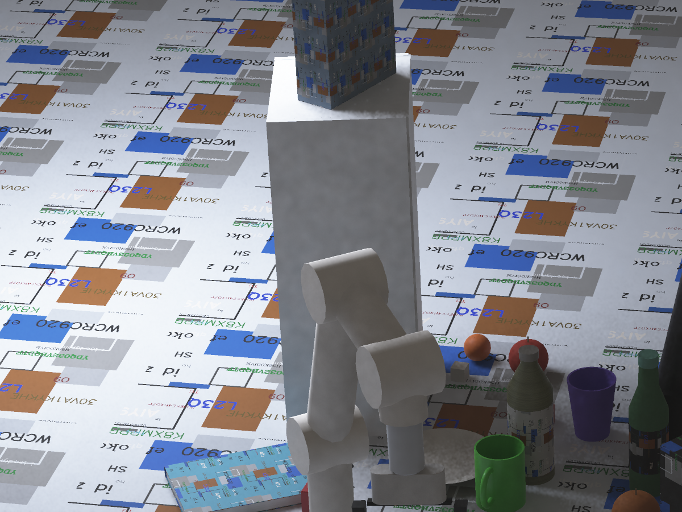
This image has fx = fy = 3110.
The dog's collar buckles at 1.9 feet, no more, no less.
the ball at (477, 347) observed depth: 16.6 feet
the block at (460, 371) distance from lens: 16.4 feet
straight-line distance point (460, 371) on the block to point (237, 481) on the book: 1.5 feet
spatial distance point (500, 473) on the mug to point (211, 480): 1.5 feet
